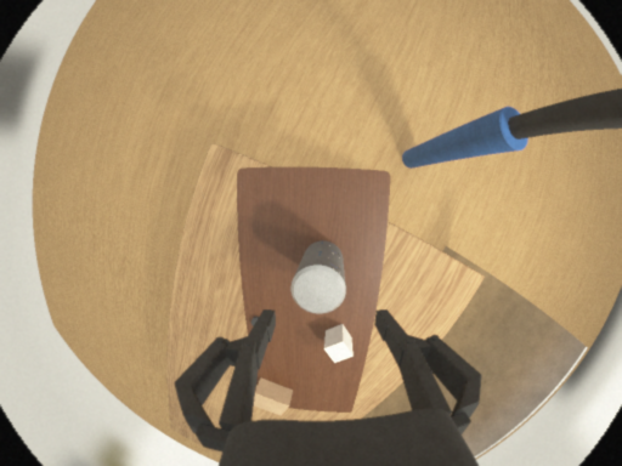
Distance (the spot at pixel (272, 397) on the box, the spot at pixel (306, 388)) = 88 mm
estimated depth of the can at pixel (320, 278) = 250 mm
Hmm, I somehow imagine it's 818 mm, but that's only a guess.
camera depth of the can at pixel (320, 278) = 250 mm
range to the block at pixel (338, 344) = 346 mm
